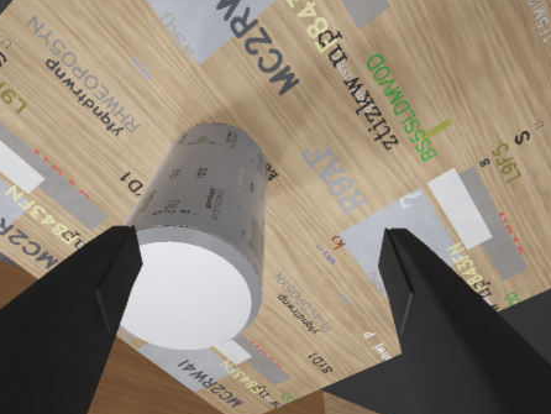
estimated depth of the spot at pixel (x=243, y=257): 15 cm
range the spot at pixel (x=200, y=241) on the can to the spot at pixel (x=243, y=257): 1.8 cm
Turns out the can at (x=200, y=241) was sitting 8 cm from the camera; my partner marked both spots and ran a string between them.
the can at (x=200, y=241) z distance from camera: 8 cm
